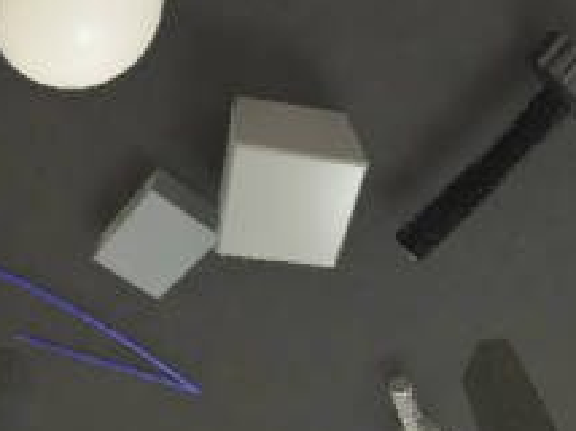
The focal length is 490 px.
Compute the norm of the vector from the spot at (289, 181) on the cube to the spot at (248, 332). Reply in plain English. approx 11.8 cm
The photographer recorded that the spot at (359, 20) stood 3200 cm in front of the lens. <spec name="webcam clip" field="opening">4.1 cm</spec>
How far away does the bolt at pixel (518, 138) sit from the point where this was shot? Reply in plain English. It's about 16.4 cm away.
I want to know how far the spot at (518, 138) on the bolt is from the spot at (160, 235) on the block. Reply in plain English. Straight line: 13.8 cm.
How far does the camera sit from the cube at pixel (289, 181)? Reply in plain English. The camera is 14.7 cm from the cube at pixel (289, 181).
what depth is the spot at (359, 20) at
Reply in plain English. Roughly 16 cm. The 3200 cm figure must have the wrong number or unit.
